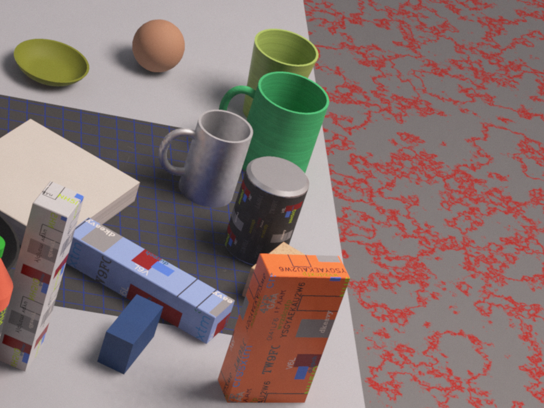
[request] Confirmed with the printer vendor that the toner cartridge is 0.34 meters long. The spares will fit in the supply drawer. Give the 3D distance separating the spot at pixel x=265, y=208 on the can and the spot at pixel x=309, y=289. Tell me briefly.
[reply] Estimated: 0.25 meters.
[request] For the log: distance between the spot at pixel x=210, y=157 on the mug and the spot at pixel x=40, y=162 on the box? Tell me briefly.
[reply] About 0.2 meters apart.
